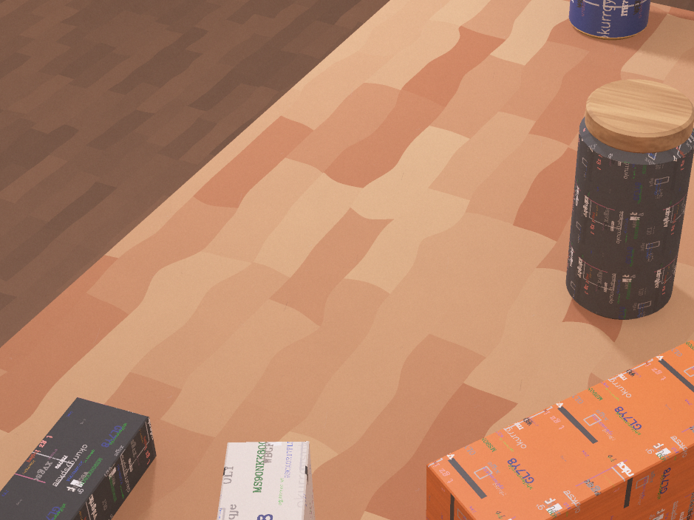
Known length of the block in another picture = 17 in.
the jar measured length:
6.4 in
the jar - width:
2.8 in
